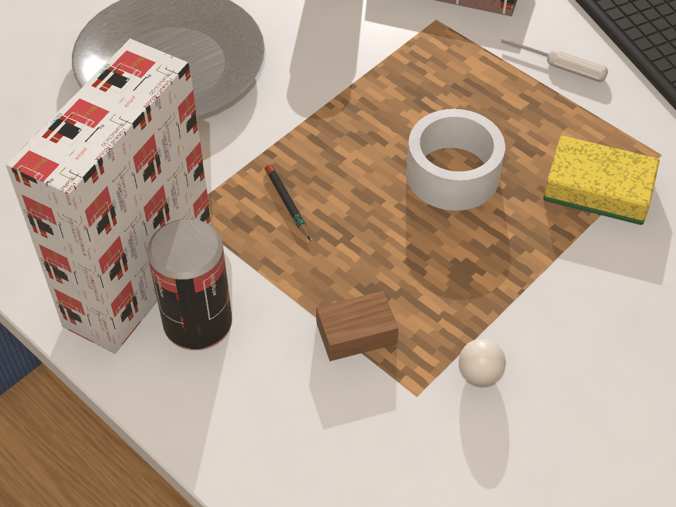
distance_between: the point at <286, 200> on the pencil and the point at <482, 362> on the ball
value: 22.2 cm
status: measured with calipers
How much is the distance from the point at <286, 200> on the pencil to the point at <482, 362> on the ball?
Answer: I get 22.2 cm.
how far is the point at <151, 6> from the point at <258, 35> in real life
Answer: 11.2 cm
